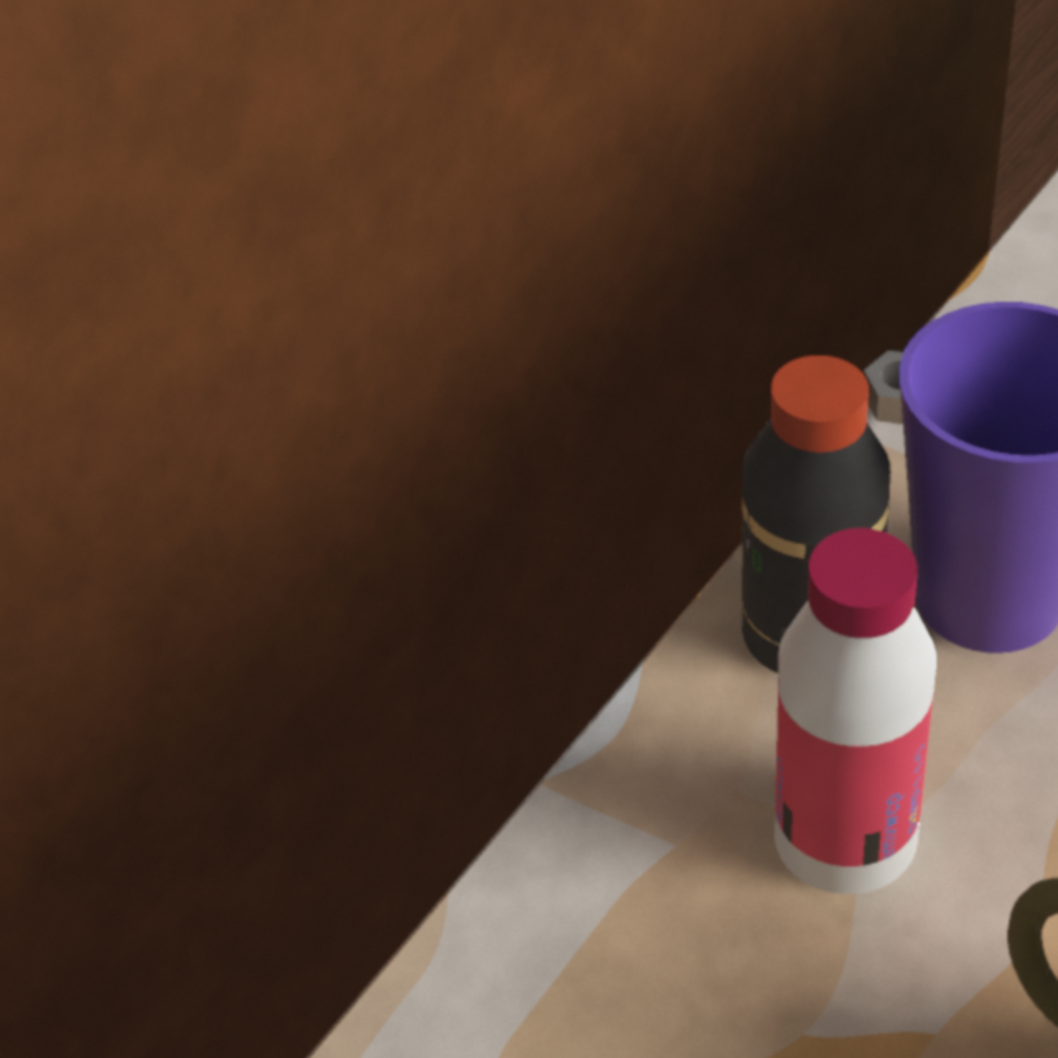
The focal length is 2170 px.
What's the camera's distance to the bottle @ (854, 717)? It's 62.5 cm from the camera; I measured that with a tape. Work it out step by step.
Distance: about 62.5 cm, as given
There's nothing to calculate: the depth is 62.5 cm.
